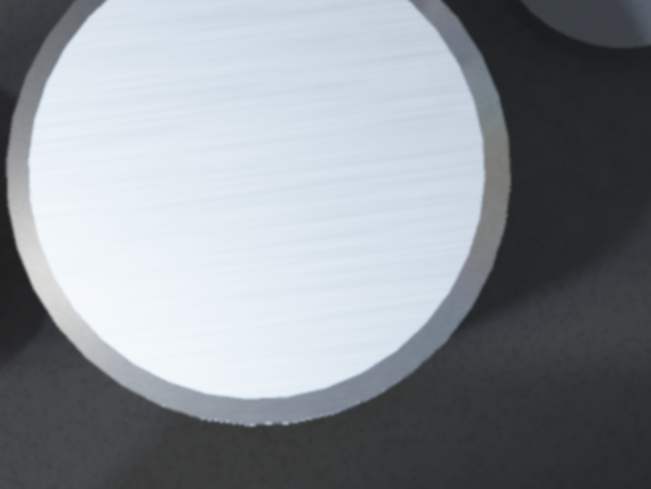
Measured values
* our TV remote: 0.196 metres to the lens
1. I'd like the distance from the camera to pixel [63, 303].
0.286 metres
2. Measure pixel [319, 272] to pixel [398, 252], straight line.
0.012 metres
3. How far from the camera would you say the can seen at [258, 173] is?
0.284 metres
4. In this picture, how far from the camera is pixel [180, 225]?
0.284 metres
